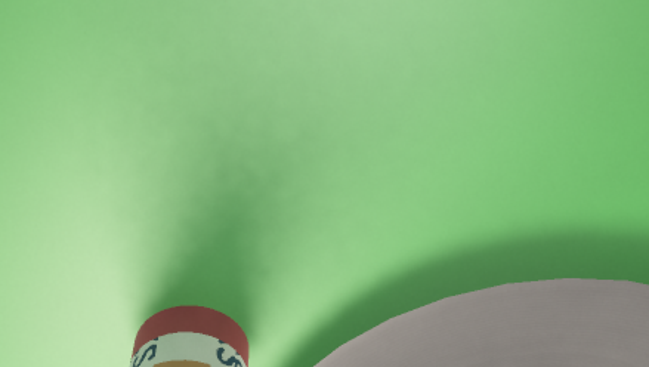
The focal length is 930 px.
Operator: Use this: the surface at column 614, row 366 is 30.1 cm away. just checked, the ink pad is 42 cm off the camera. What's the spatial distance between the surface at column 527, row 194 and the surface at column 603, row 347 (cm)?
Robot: 6.1 cm
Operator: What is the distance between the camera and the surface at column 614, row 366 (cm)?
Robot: 30.1 cm
